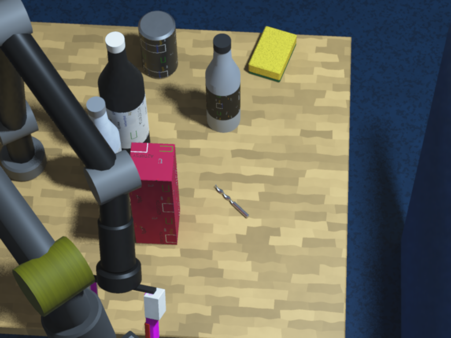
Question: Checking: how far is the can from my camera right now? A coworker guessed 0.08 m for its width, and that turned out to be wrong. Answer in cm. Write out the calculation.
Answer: Physical size ≈ 6.4 cm
Opposite edges: (140, 45), (176, 43)
Apparent size = √((176 − 140)² + (45 − 43)²) = 36 px
Focal length ≈ 1280 px
Distance = focal length × physical size ÷ apparent size = 1280 × 6.4 ÷ 36 = 227.6 cm
